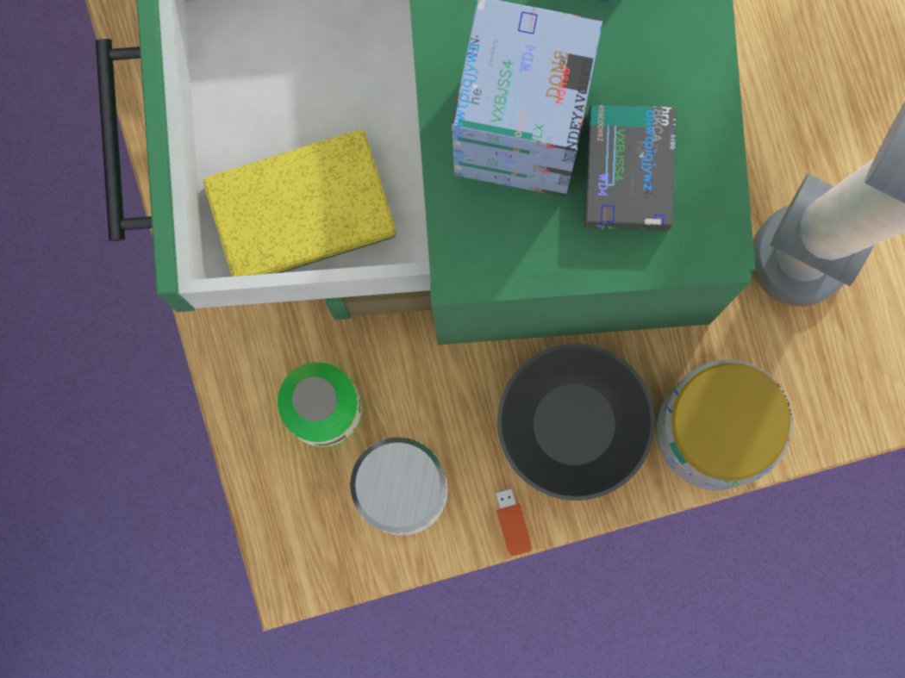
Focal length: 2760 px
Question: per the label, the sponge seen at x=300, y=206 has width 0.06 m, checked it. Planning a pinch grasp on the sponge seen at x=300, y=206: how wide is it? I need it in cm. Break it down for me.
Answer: Real size = 6.0 cm (given)
Answer: 6.0 cm
